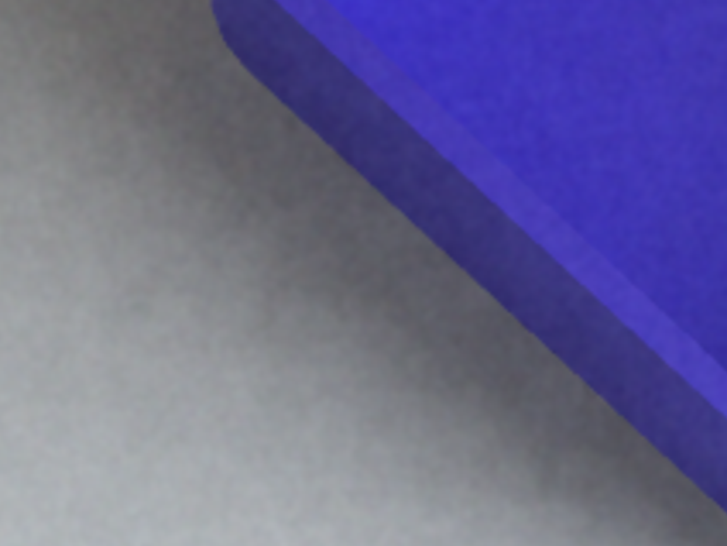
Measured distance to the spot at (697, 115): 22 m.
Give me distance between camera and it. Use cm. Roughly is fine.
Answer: It looks closer to 22 centimetres, so I'd double-check that 22 m.
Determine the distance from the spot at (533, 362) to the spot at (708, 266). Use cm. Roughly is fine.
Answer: roughly 3 centimetres
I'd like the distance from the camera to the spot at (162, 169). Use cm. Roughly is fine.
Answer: roughly 21 centimetres
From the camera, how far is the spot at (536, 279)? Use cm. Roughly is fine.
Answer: roughly 19 centimetres
